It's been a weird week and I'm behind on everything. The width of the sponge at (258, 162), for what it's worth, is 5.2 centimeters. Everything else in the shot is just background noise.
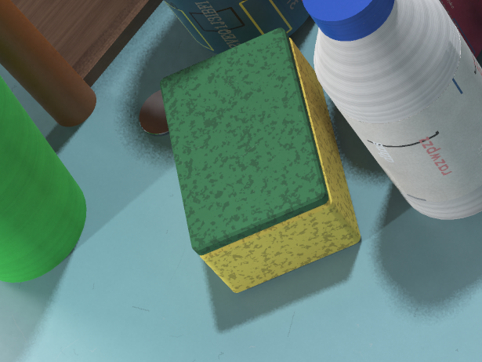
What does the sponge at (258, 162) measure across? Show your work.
Physical span ~ 5.2 cm (as stated)
No estimate is needed, so the answer is 5.2 cm.
